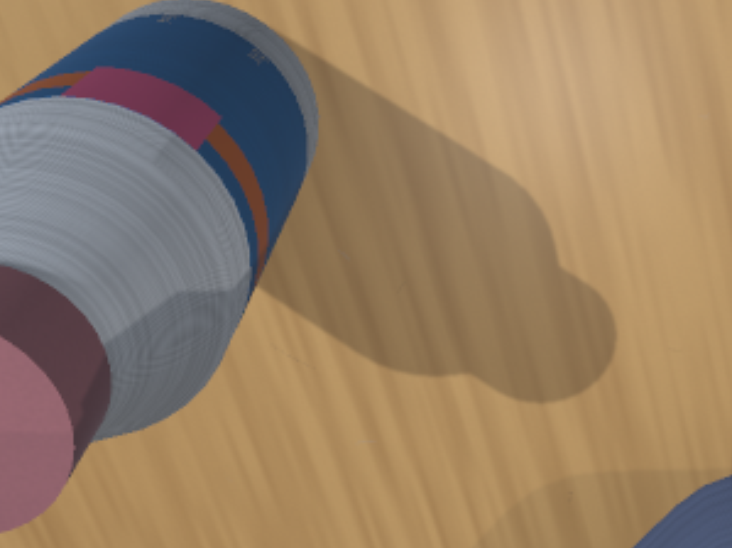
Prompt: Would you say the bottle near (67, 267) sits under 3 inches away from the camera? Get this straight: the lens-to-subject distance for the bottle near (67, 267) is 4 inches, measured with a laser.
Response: Nope.

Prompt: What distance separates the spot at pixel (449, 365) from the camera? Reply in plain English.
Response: 7.2 inches from the camera.

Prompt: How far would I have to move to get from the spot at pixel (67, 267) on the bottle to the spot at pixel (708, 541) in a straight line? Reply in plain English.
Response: 4.7 inches

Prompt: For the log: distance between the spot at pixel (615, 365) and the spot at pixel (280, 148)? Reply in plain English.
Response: 2.8 inches

